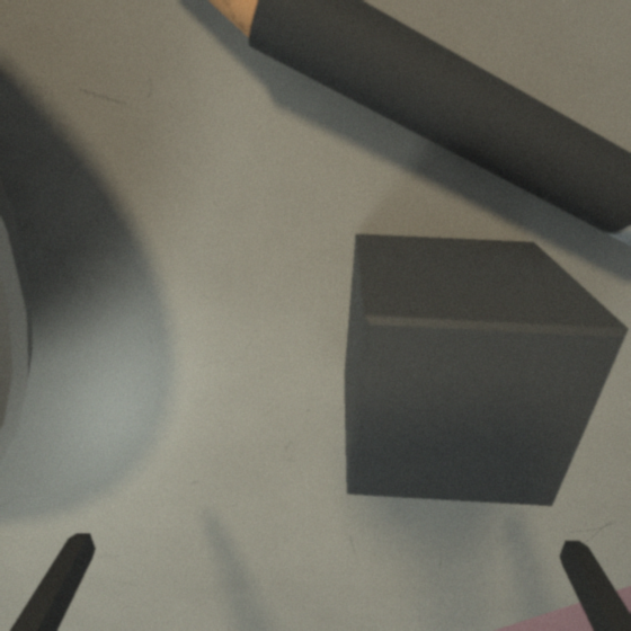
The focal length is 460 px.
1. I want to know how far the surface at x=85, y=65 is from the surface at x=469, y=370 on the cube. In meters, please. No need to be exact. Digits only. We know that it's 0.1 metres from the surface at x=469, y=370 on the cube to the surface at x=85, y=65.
0.1
